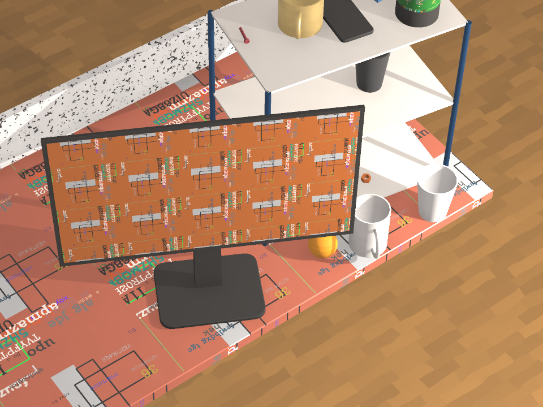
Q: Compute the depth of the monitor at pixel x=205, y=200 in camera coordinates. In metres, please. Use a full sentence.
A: The distance between the lens and the monitor at pixel x=205, y=200 is 2.81 meters.
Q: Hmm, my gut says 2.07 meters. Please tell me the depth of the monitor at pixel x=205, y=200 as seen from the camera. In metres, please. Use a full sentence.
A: The distance between the lens and the monitor at pixel x=205, y=200 is 2.81 meters.
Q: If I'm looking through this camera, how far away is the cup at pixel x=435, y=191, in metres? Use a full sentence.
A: The camera sees the cup at pixel x=435, y=191 at a depth of 3.19 meters.
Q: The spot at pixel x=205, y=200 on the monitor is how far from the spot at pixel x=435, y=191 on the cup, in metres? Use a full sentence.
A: The distance from the spot at pixel x=435, y=191 on the cup to the spot at pixel x=205, y=200 on the monitor is 0.62 meters.
